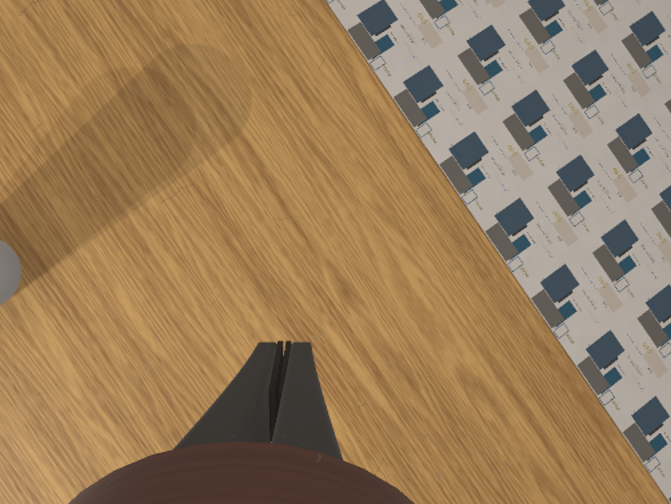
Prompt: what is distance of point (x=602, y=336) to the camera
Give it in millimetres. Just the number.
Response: 1363

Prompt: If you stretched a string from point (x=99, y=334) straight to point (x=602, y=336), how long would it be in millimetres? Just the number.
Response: 1351

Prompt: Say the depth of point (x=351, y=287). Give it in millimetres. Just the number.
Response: 355

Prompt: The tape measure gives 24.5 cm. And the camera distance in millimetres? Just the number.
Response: 245

